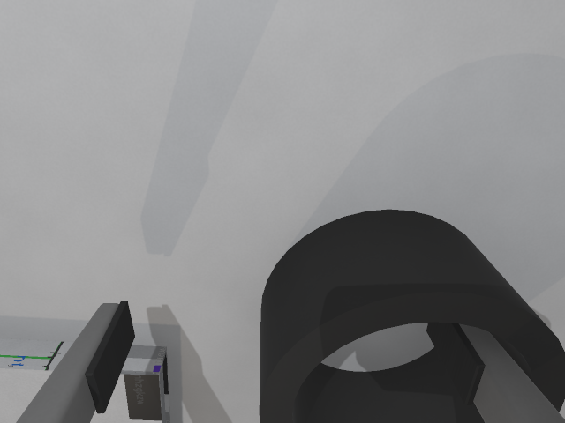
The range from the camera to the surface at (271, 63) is 12cm.
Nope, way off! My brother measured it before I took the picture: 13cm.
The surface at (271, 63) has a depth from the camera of 13cm.
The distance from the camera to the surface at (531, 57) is 13cm.
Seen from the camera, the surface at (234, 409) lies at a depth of 21cm.
